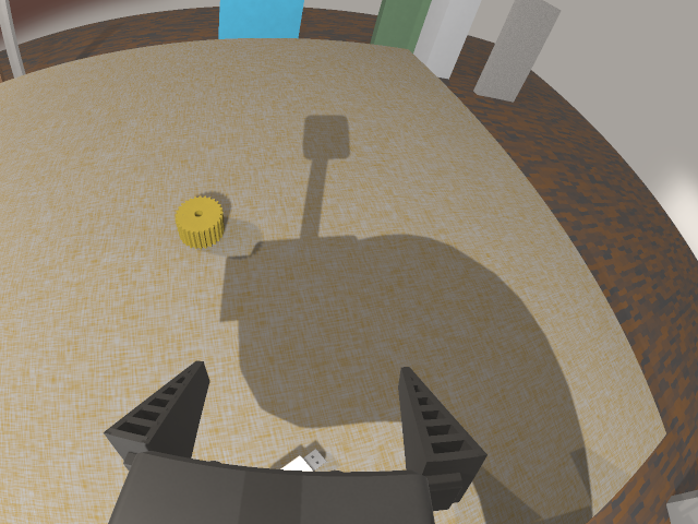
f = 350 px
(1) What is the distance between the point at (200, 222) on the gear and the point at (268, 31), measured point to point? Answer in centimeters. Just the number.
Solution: 209.6
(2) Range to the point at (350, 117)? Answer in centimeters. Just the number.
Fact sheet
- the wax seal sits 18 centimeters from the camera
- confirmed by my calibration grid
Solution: 47
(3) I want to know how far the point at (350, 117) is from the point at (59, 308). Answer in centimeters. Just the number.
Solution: 43.3
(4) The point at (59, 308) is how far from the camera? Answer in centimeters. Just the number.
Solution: 22.7
